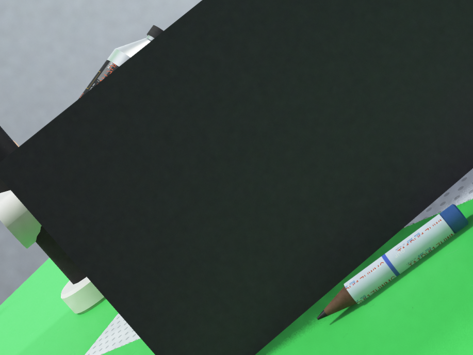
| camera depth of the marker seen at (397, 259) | 52.3 cm |
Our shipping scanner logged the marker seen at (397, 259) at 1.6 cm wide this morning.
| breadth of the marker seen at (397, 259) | 1.6 cm |
